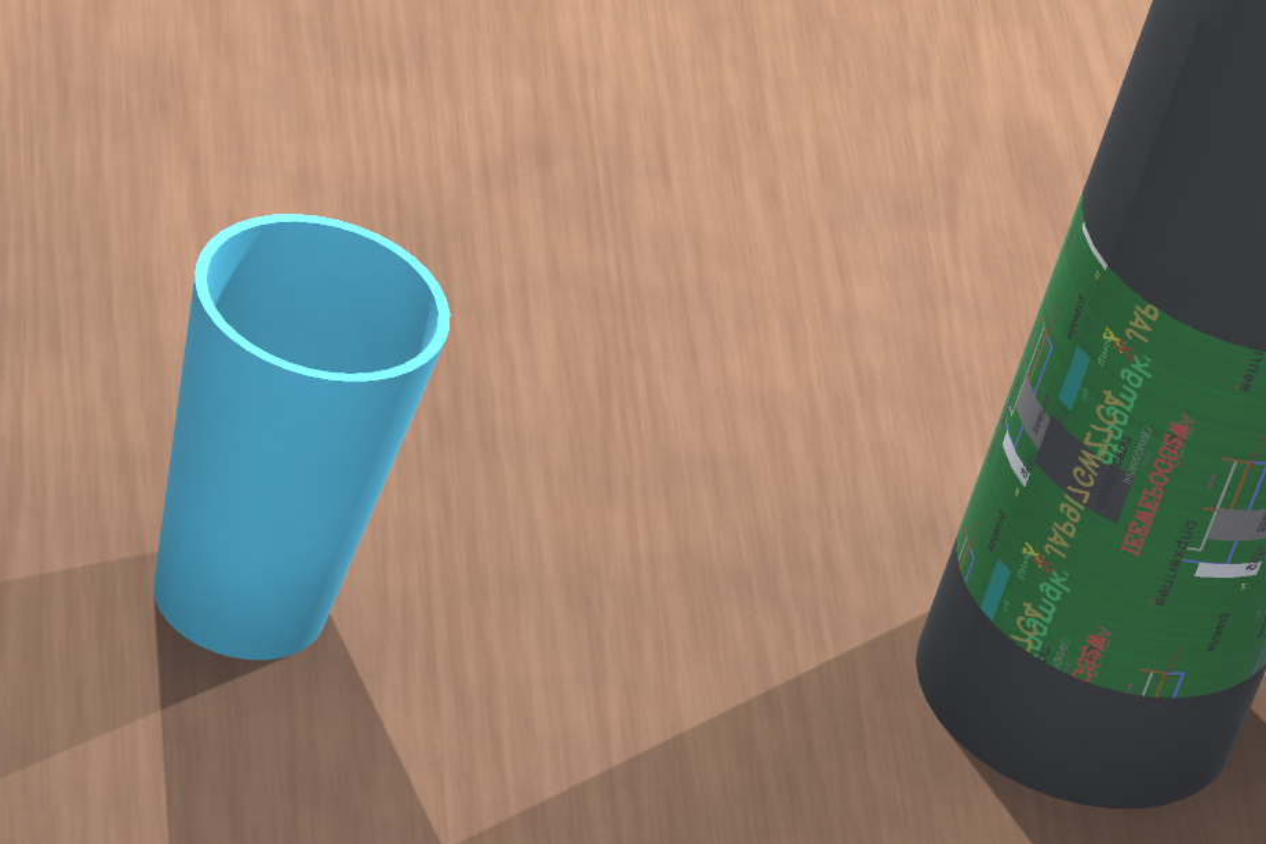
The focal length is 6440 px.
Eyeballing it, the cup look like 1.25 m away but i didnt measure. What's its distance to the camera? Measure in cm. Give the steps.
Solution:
Actual span ≈ 11.5 cm
Edges: (274, 658), (332, 220)
Span in the image = √((332 − 274)² + (658 − 220)²) = 442 px
Distance from the camera = focal length × actual span ÷ span in the image = 6440 × 11.5 ÷ 442 = 167.6 cm
